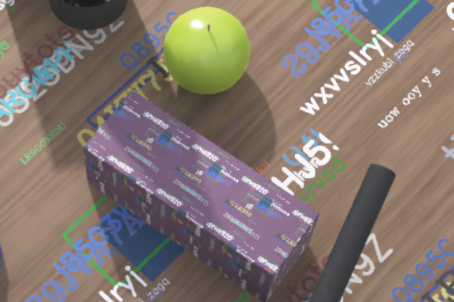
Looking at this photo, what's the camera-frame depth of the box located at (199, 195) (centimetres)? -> ~94.9 cm
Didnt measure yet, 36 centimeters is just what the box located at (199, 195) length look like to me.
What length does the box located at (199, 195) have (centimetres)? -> ~19.8 cm
